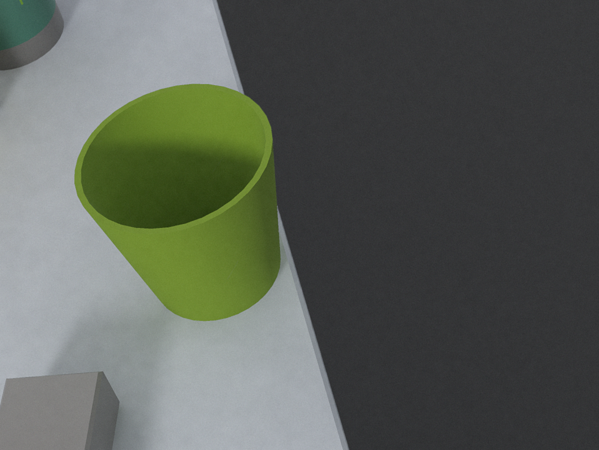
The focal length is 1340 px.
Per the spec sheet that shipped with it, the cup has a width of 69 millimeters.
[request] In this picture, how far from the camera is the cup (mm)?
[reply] around 531 millimeters
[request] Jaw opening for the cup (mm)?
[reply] 69 millimeters
